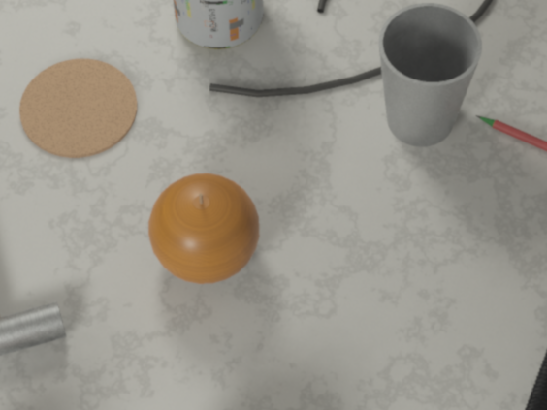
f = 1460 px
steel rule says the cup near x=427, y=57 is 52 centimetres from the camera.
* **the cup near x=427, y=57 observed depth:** 52 centimetres
